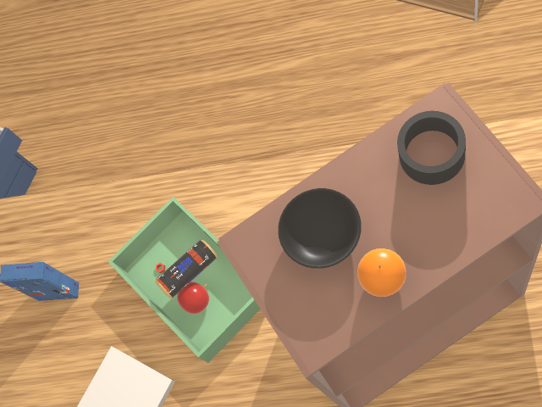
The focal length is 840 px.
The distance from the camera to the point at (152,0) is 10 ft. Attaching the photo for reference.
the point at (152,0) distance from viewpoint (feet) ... 10
